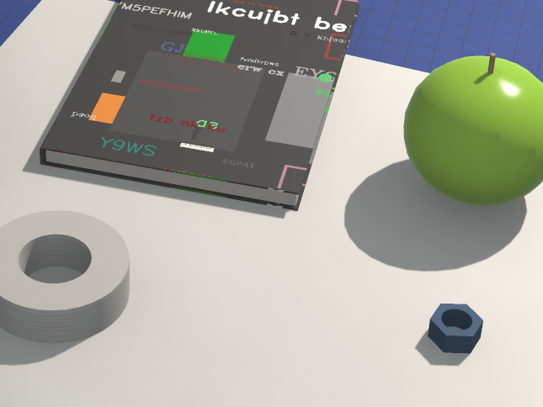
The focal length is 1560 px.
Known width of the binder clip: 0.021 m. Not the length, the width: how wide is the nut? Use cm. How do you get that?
Distance from the camera ≈ 65.1 cm
Endpoints: (430, 325), (480, 332)
Size in pixels = √((480 - 430)² + (332 - 325)²) = 50 px
Actual size = distance from the camera · size in pixels / focal length = 65.1 · 50 / 1560 = 2.1 cm
